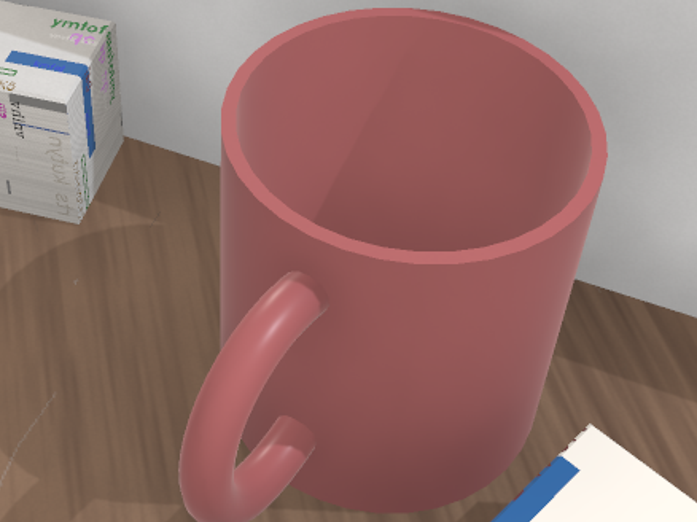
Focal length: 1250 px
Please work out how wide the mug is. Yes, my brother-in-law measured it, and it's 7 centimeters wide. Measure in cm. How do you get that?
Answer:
True size = 7.0 cm (given)
There's nothing to calculate: the width is 7.0 cm.
